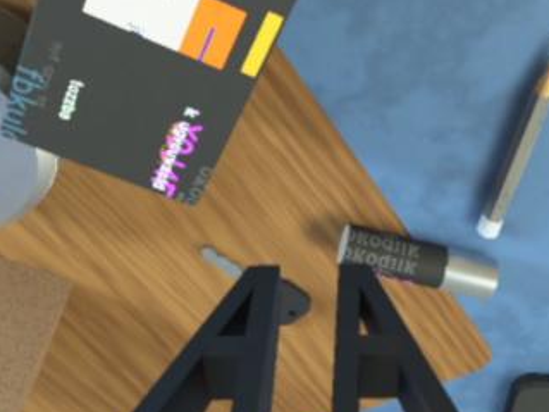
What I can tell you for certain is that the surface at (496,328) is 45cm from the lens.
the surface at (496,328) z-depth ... 45cm.
